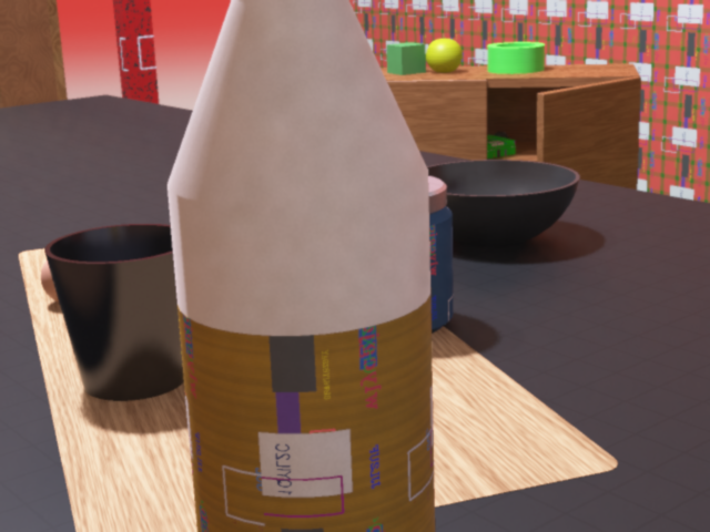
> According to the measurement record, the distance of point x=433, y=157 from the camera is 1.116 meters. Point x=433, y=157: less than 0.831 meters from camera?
No
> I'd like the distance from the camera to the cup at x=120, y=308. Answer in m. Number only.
0.531
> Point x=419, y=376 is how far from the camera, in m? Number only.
0.28
